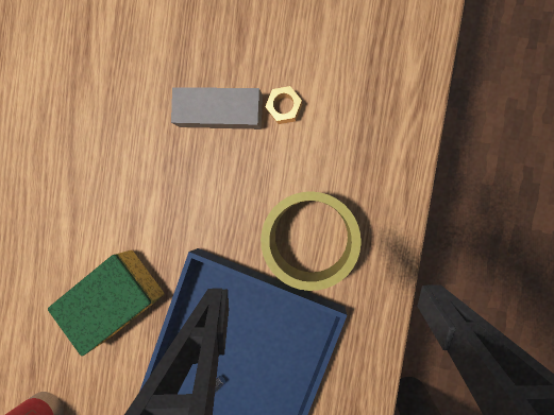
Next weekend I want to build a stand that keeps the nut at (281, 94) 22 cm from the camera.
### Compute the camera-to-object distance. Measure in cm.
37.6 cm.

